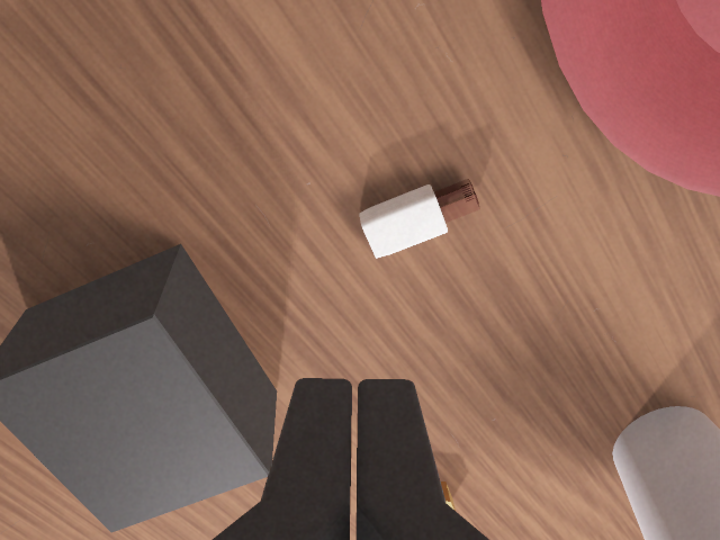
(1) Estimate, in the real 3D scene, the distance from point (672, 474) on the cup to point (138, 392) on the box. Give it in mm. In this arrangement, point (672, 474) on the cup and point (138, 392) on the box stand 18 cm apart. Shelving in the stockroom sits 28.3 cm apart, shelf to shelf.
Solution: 180 mm
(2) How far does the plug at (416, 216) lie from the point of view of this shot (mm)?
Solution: 184 mm
